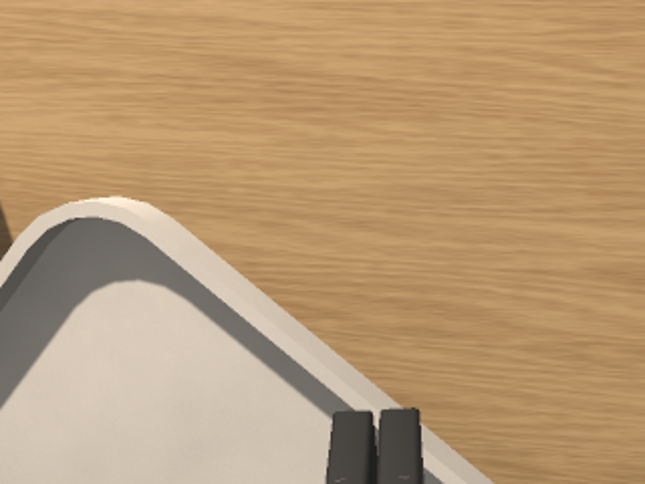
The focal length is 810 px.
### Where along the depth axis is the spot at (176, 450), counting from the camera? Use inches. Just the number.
12.4

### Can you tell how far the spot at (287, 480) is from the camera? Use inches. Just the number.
12

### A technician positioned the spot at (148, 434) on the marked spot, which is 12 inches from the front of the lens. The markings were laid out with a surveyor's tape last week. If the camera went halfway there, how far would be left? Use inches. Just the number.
6

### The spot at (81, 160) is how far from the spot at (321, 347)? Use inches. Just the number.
4.2

